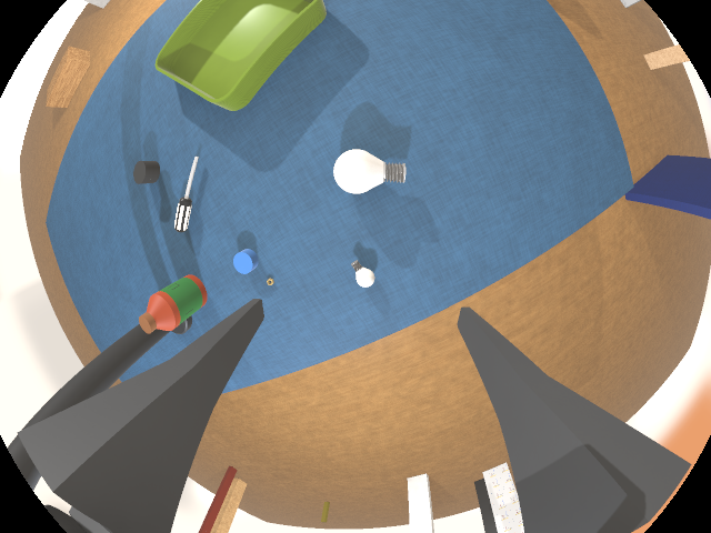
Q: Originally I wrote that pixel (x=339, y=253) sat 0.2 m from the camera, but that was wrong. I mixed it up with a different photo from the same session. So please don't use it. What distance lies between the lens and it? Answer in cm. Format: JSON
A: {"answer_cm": 34.5}
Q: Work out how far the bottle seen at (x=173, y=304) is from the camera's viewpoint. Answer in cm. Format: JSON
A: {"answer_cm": 30.1}
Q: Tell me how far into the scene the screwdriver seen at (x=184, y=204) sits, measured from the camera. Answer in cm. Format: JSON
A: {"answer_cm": 31.7}
